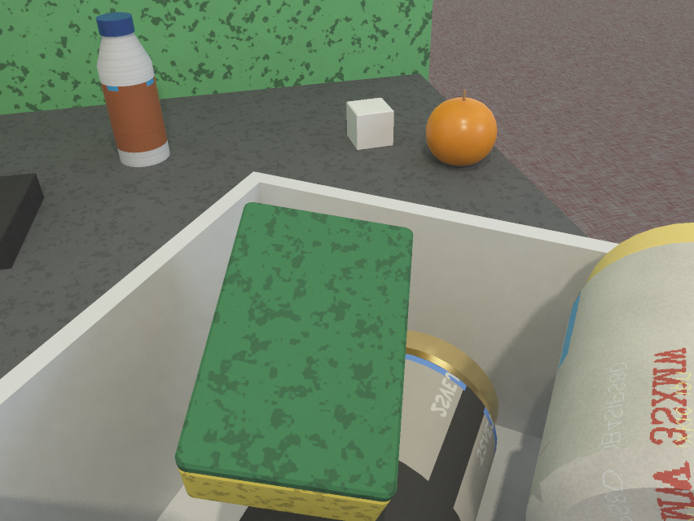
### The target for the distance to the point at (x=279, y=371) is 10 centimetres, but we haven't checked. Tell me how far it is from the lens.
18 centimetres

